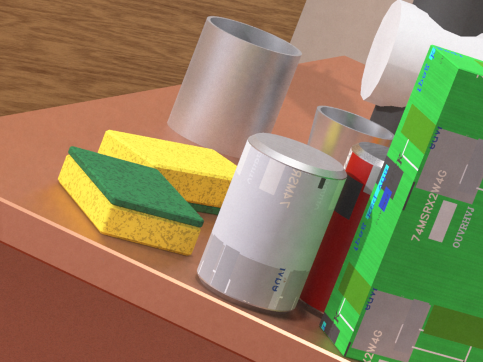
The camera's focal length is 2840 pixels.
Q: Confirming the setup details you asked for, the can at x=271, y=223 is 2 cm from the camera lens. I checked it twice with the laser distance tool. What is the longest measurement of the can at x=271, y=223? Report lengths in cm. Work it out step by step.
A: 2 cm can't be right, so I'll go by the picture.
Distance ≈ 197.8 cm
Edge pixels: (239, 304), (303, 143)
Size in pixels = √((303 − 239)² + (304 − 143)²) = 173 px
Real size = distance × size in pixels ÷ focal length = 197.8 × 173 ÷ 2840 = 12.0 cm
